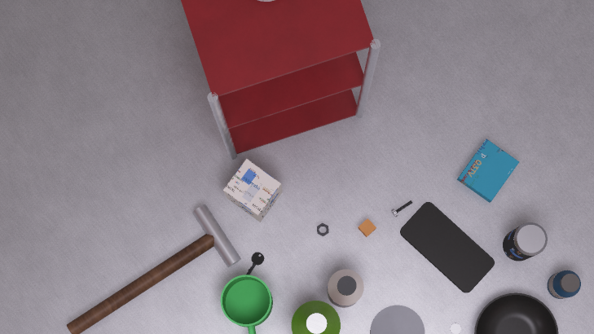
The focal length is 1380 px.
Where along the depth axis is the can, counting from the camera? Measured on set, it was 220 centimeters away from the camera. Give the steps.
Depth ≈ 220.0 cm, as given
No estimate is needed, so the answer is 220.0 cm.
